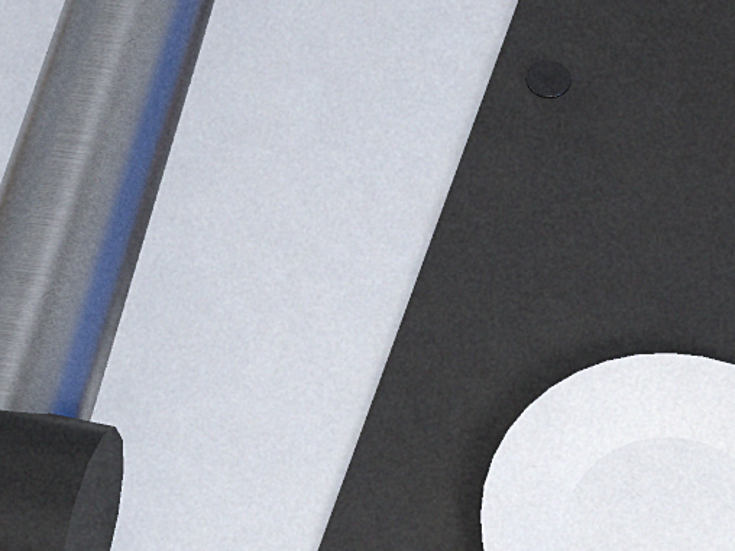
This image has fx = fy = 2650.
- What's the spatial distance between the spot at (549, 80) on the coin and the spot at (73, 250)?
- 49 cm.
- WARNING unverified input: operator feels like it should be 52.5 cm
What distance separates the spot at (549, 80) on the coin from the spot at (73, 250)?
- 49 cm.
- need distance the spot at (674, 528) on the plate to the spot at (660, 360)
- 8.1 cm.
